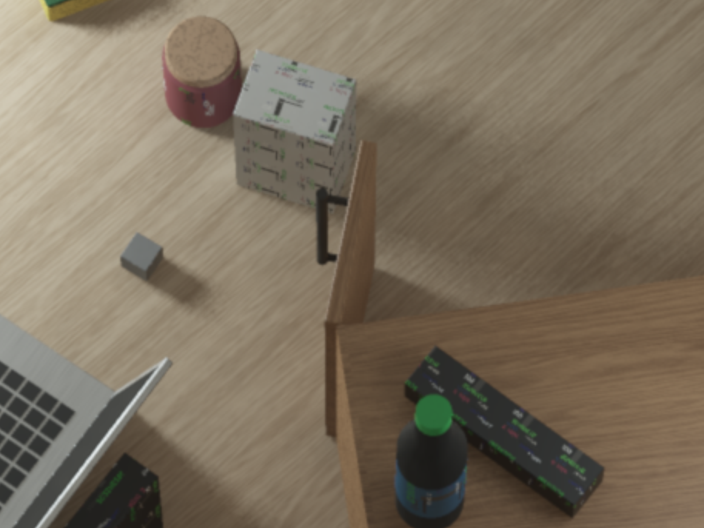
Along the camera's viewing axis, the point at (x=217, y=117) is 536 cm out.
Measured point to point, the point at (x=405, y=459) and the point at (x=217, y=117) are 68 cm apart.
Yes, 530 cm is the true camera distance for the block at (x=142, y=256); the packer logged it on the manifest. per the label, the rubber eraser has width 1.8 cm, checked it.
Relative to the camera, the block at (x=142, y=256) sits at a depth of 530 cm.
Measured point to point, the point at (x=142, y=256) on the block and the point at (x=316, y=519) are 30 cm apart.
